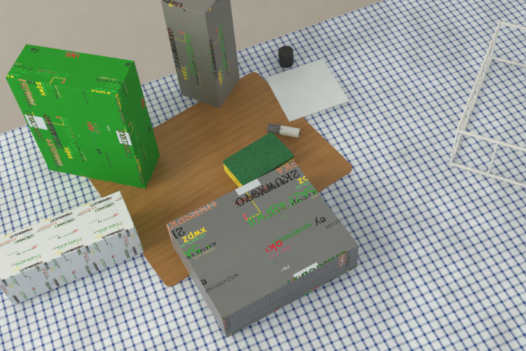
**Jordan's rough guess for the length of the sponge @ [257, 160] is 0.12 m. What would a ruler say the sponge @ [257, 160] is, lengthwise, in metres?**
around 0.095 m

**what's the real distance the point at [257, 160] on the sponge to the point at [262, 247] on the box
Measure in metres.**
around 0.171 m

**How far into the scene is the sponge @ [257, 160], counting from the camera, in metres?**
around 1.139 m

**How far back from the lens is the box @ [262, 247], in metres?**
around 1.012 m

